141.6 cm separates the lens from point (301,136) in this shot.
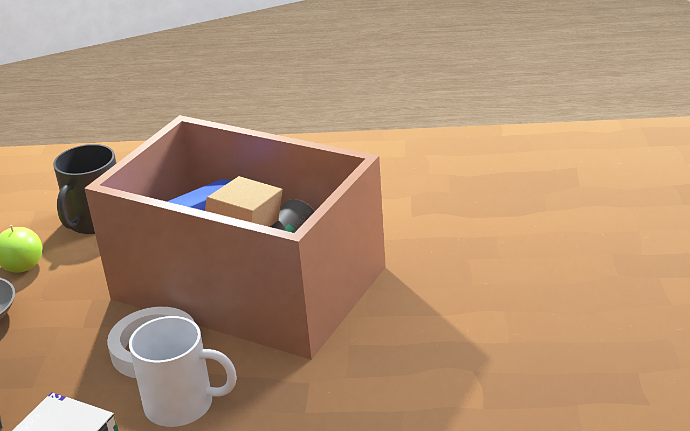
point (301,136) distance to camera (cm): 141.6
